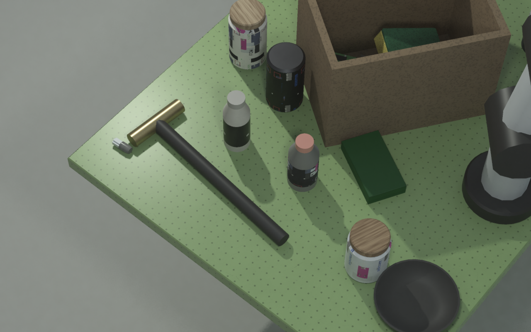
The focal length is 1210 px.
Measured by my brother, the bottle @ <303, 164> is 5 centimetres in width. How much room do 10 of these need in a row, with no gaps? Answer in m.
0.5 m.
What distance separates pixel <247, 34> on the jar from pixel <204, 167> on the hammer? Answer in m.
0.25 m.
